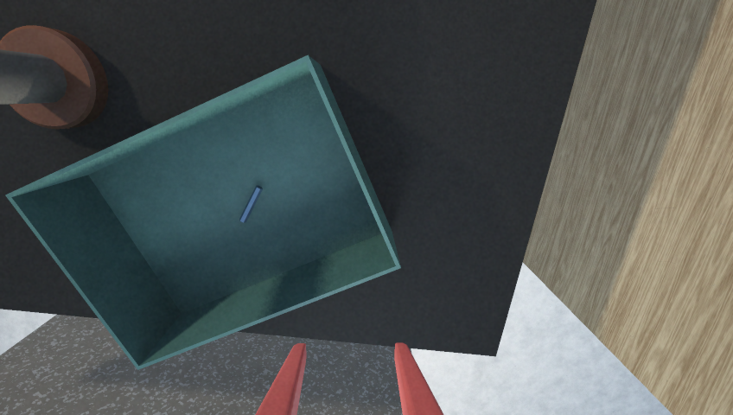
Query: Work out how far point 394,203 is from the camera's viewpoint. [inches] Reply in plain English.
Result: Measured from the camera, point 394,203 is 15.4 inches away.
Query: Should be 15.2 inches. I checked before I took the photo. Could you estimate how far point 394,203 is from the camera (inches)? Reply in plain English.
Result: Relative to the camera, point 394,203 sits at a depth of 15.2 inches.
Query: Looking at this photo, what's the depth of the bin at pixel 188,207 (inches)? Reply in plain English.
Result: The bin at pixel 188,207 has a depth from the camera of 15 inches.
